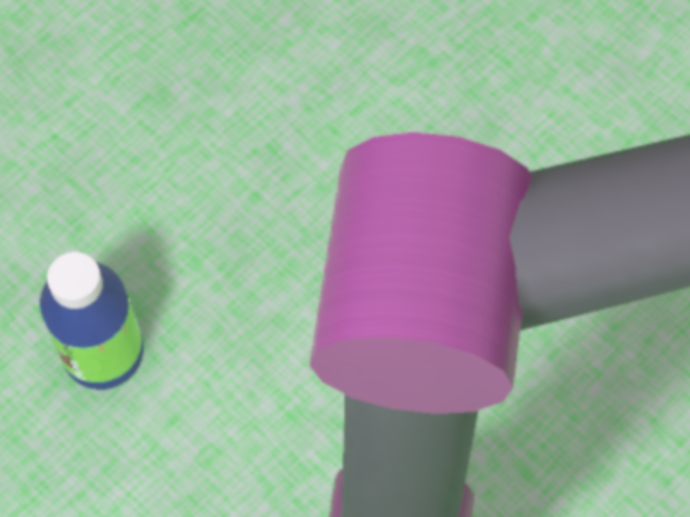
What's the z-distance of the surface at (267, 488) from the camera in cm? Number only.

143.6

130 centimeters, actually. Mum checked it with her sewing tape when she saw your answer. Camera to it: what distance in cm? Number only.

130

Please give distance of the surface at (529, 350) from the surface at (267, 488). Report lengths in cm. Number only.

16.9

